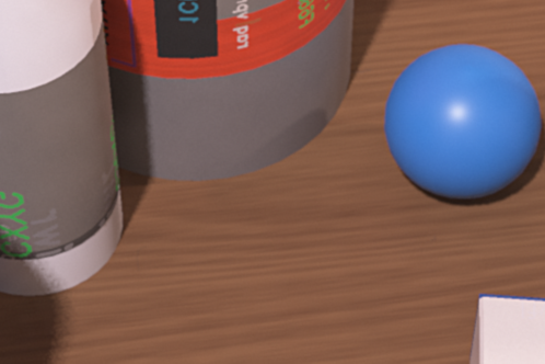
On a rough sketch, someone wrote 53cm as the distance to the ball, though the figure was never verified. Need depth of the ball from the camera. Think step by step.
True size ≈ 3.9 cm
Edge pixels: (384, 121), (540, 121)
Size in the image = 540 − 384 = 156 px
Focal length ≈ 1710 px
Depth = focal length × true size / size in the image = 1710 × 3.9 / 156 = 42.8 cm
